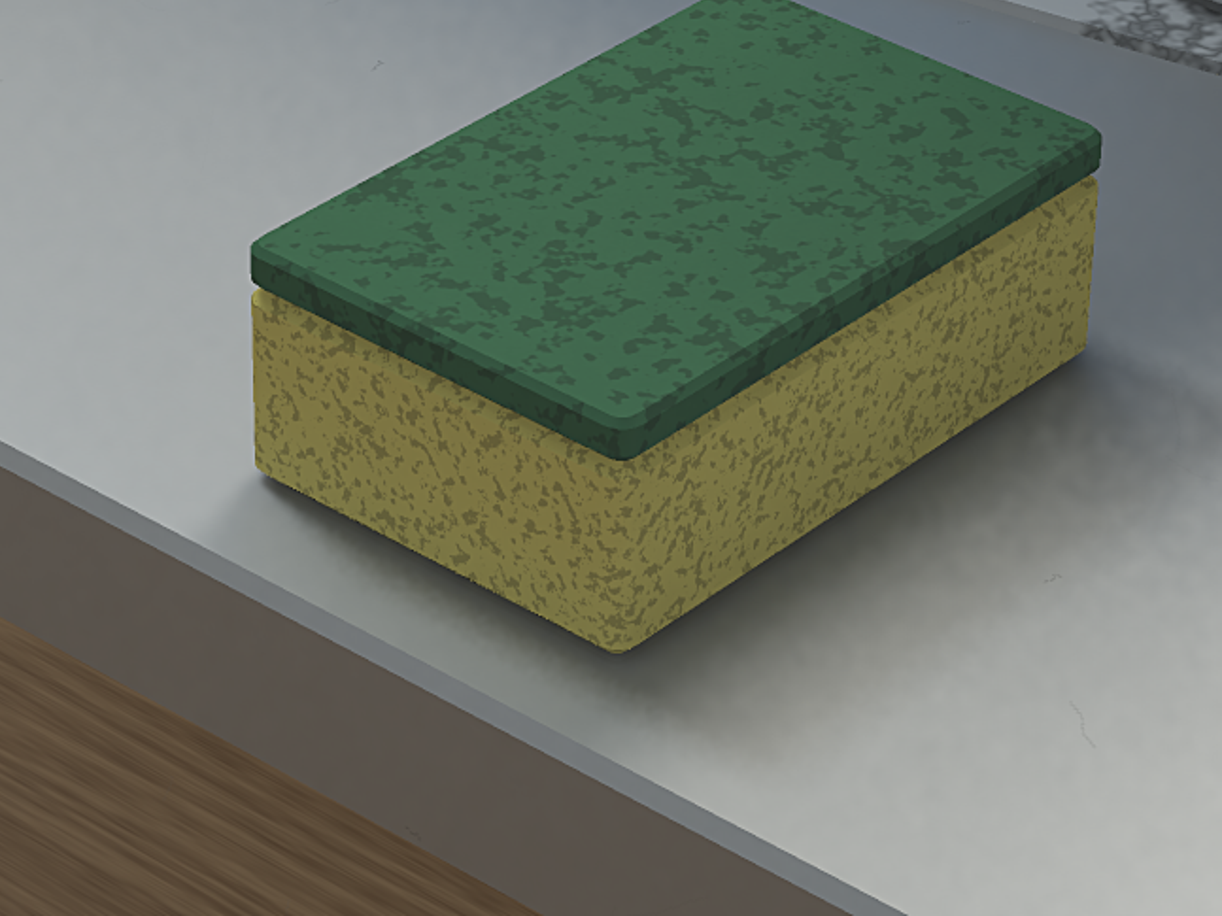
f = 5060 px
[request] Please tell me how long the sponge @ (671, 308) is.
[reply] About 10.7 cm.
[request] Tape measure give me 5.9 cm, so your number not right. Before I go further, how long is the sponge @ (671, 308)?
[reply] 5.9 cm.
